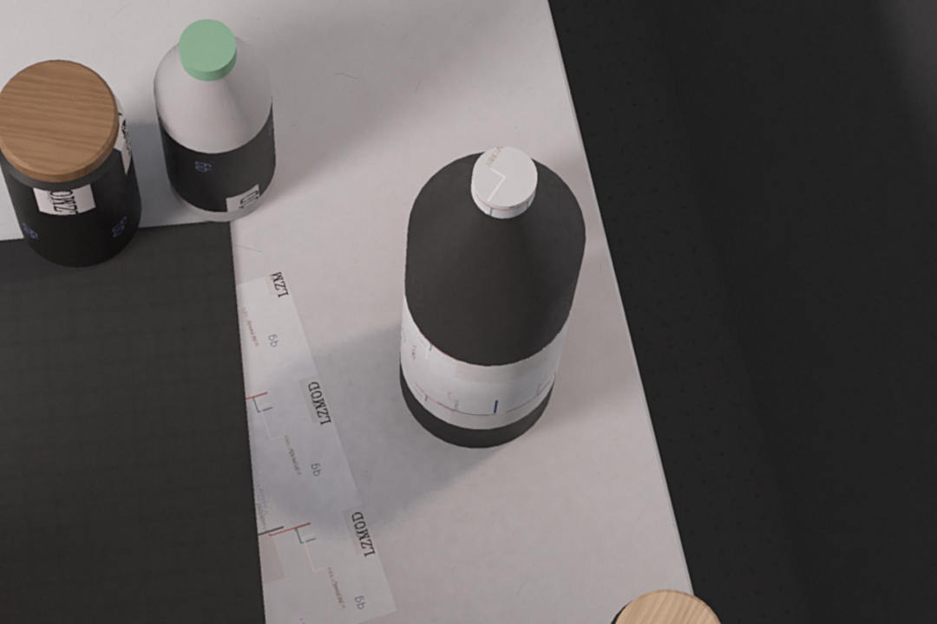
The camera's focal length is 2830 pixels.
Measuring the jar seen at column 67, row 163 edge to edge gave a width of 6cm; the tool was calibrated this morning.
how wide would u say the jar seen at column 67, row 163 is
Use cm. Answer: 6cm.
